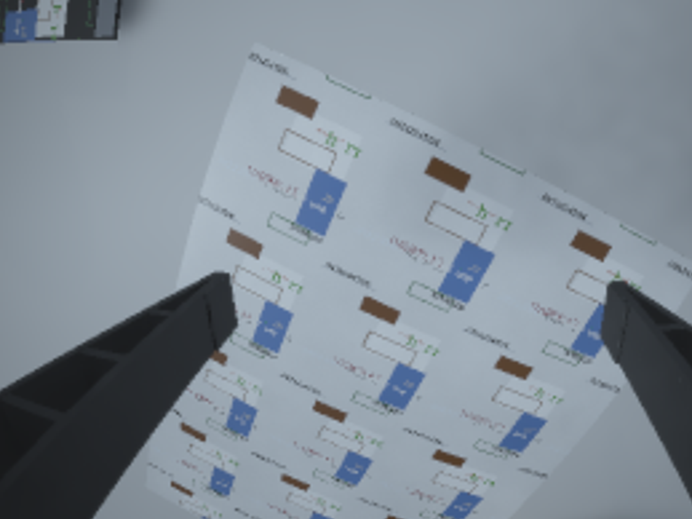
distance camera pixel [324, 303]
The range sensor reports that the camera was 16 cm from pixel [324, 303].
16 cm
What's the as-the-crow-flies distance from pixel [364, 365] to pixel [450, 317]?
3.6 cm
